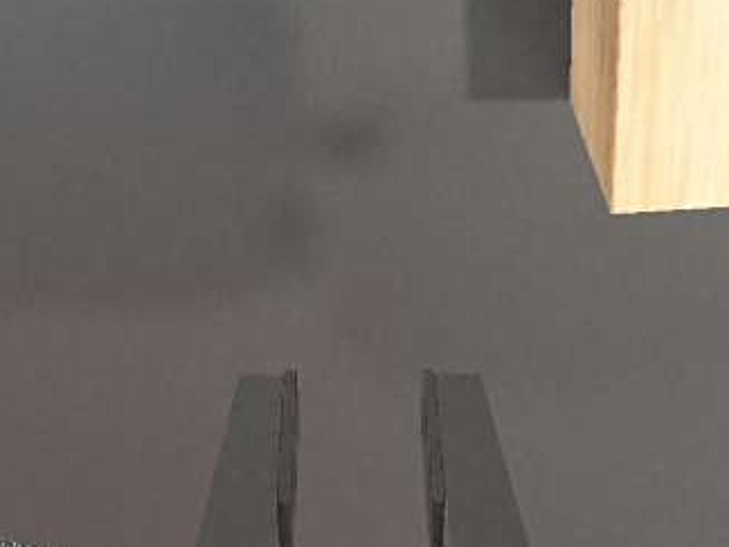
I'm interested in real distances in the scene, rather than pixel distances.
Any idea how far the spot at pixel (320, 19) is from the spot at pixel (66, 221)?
2.5 inches
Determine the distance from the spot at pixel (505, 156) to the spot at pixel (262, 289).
2.1 inches
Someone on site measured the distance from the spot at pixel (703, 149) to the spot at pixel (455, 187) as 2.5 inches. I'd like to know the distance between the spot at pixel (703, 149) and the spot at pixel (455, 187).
2.5 inches
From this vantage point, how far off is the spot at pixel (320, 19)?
8 inches
